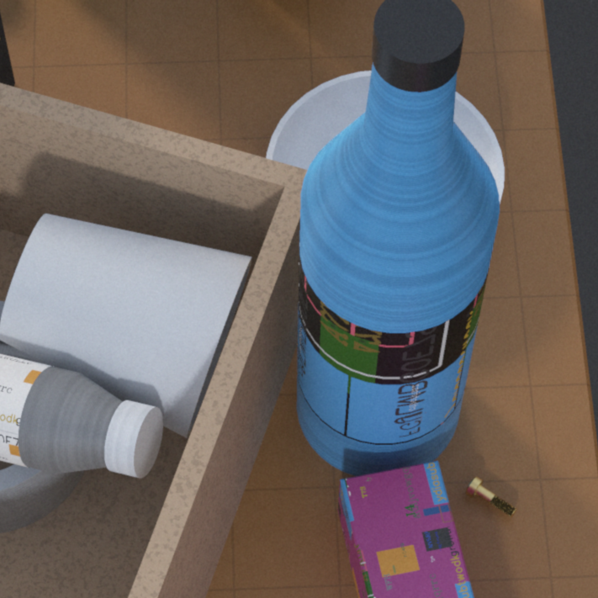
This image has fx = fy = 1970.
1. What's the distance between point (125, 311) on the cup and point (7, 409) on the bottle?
roughly 6.3 cm
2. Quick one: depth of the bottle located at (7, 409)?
roughly 80.5 cm
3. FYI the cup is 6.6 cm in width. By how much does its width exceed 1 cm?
5.6 cm
